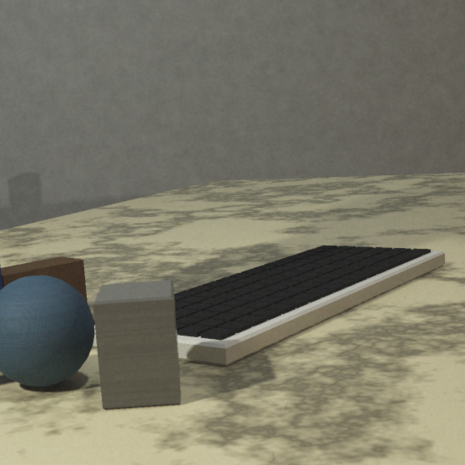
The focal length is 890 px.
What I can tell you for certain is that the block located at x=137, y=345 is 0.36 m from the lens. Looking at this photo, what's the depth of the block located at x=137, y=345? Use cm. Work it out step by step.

Distance from the camera = 36.0 cm, as given
So the depth is 36.0 cm.
